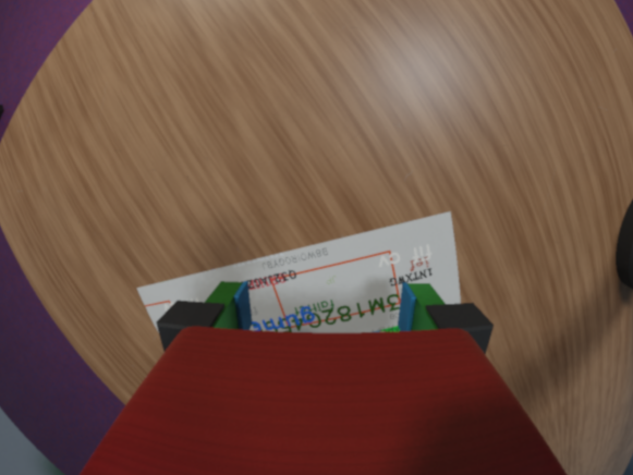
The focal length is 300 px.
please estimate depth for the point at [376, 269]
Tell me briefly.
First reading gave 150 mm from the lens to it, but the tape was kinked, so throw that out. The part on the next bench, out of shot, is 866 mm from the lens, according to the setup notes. Maybe 170 mm.
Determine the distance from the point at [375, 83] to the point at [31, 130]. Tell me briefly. It's about 265 mm.
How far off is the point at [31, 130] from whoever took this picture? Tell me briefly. That's 156 mm.
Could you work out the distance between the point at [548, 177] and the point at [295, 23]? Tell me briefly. ~175 mm
